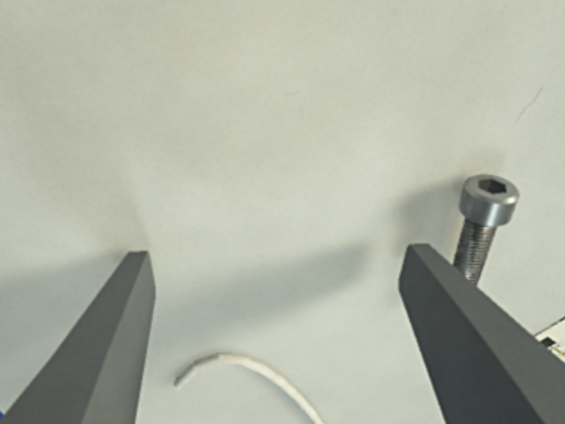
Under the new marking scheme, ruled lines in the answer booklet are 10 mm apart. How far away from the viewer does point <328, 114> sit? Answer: Around 91 mm
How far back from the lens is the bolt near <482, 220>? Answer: Around 104 mm
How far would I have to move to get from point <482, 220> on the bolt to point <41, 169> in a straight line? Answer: Around 108 mm
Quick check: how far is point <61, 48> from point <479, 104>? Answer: Around 93 mm
